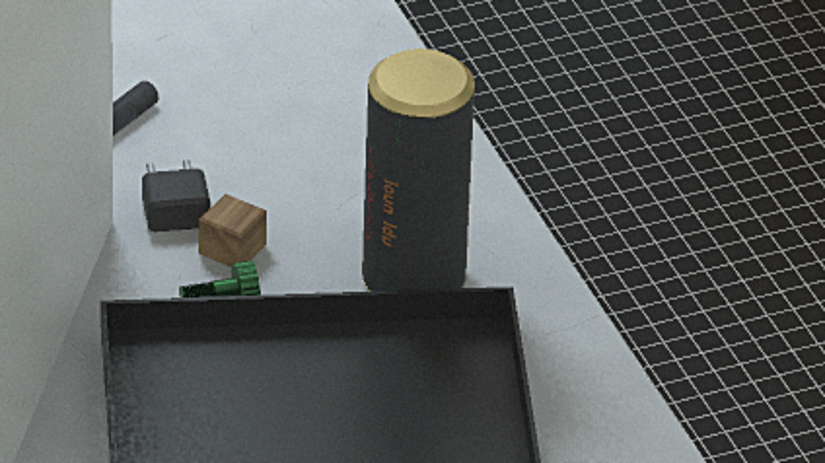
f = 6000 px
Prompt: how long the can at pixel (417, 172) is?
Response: 0.13m.

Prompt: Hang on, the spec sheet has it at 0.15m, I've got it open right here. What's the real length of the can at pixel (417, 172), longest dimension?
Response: 0.15m.

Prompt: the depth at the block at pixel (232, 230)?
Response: 3.64m.

